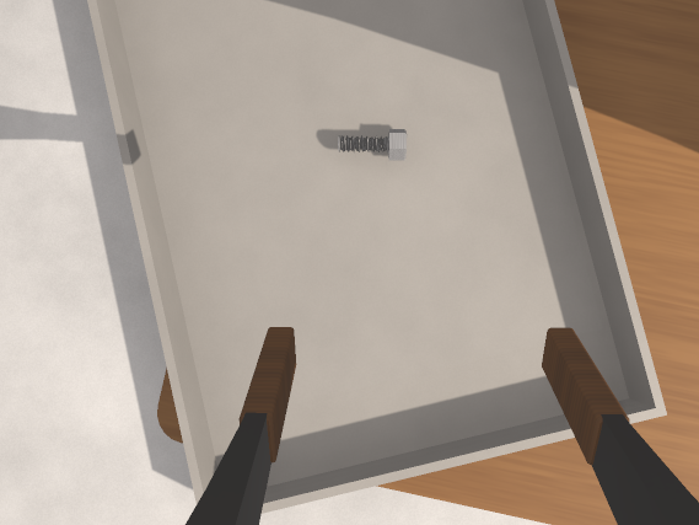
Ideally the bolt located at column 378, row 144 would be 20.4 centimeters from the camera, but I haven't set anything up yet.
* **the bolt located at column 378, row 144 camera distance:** 24.7 centimeters.
